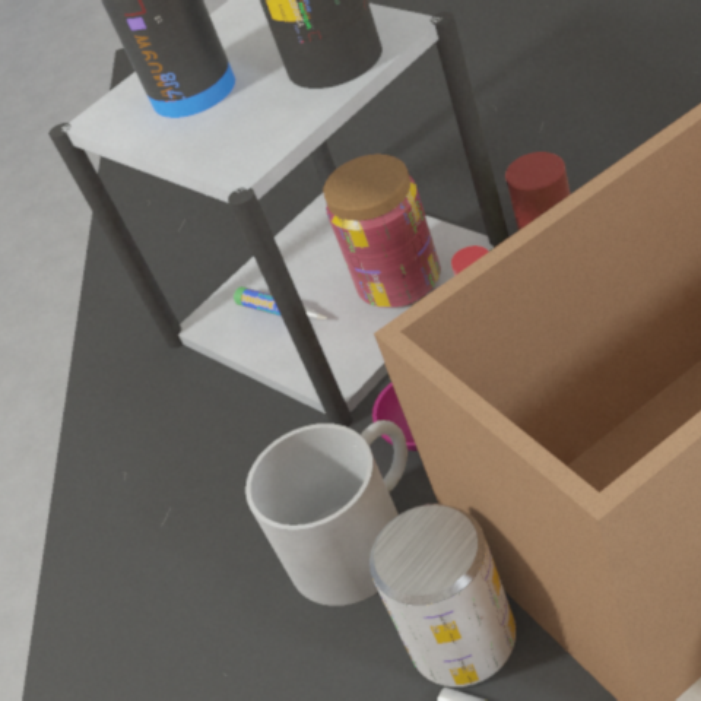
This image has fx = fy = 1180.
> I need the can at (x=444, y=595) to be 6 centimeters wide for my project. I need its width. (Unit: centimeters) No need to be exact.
7
